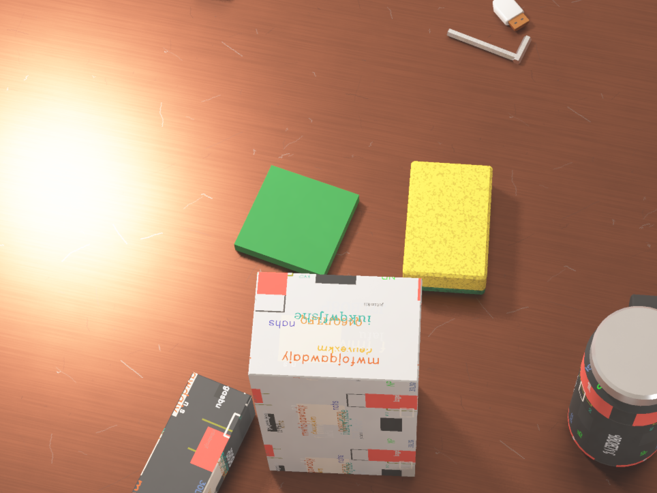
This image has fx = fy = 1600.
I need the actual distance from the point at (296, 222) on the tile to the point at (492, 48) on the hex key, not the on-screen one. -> roughly 21 cm
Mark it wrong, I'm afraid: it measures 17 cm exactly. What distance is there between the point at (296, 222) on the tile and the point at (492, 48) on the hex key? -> It comes to 17 cm.
